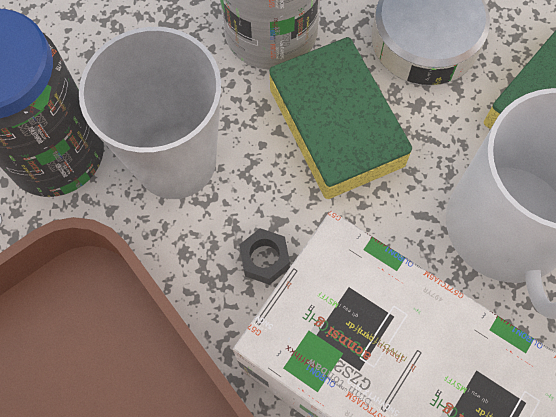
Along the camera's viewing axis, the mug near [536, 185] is 525 mm out.
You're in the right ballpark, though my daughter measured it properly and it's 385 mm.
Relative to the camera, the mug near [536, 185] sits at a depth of 385 mm.
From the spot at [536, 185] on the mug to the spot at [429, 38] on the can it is 97 mm.
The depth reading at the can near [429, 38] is 390 mm.
